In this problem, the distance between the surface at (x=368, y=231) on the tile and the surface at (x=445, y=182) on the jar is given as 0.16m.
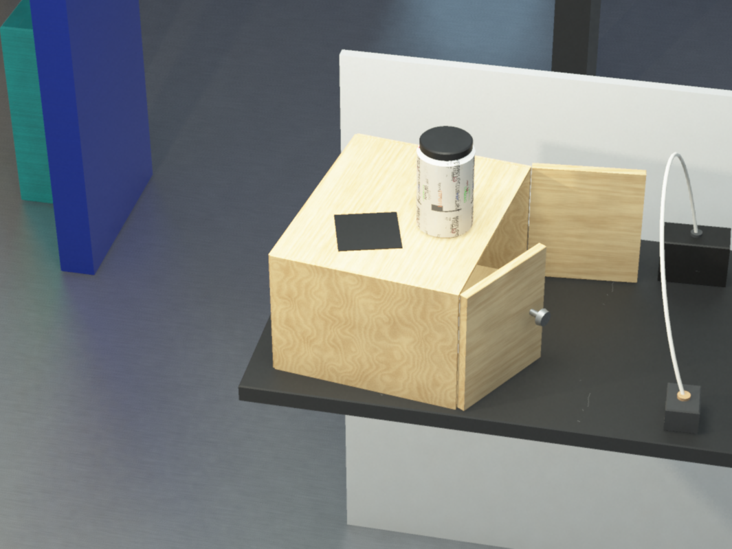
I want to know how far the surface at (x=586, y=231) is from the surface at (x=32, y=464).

Roughly 1.69m.

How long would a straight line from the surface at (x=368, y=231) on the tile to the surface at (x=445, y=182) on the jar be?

0.16m.

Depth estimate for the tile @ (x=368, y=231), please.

Roughly 3.13m.

